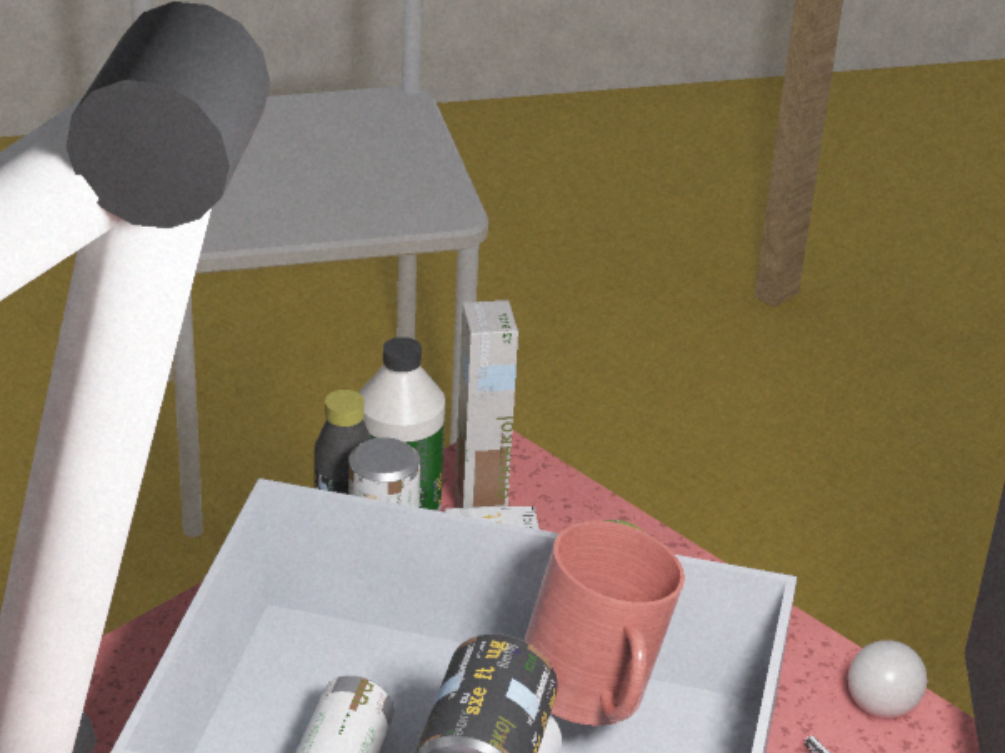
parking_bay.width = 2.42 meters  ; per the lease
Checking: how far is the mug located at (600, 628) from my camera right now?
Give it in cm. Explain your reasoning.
Physical size ≈ 13.9 cm
Edge pixels: (567, 718), (631, 526)
Apparent size = √((631 - 567)² + (718 - 526)²) = 202 px
Focal length ≈ 2140 px
Distance from the camera = focal length · physical size / apparent size = 2140 · 13.9 / 202 = 147.3 cm
